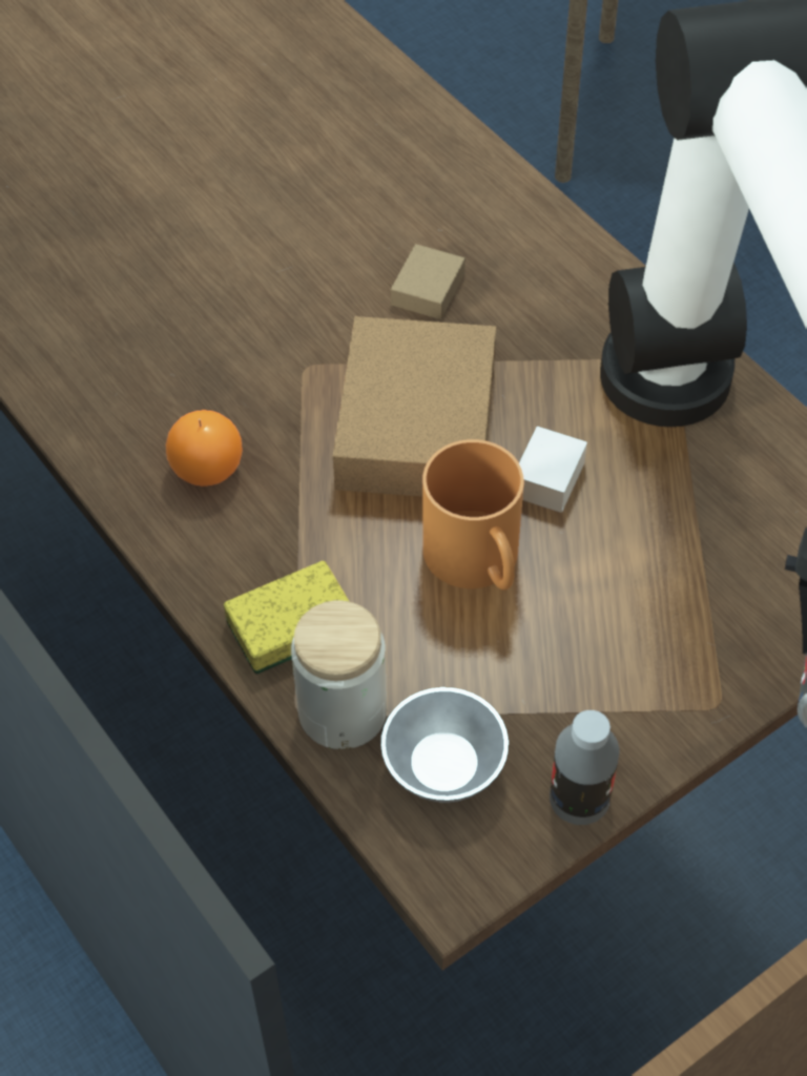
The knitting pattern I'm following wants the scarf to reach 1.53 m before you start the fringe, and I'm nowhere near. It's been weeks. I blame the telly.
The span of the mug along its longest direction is 0.14 m.
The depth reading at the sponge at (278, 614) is 1.6 m.
